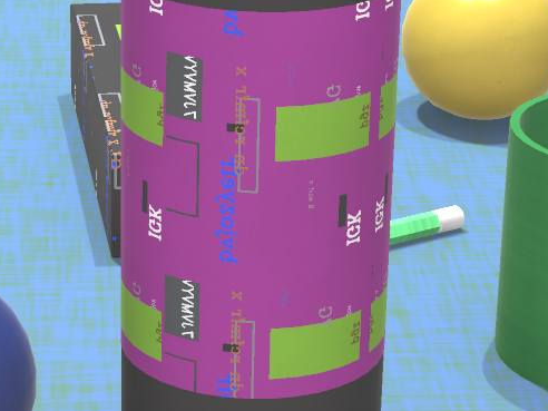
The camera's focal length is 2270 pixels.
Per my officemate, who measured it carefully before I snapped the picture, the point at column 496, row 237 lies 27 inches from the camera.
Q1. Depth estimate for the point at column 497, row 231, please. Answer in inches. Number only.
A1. 27

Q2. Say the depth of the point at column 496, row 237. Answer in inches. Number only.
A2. 27

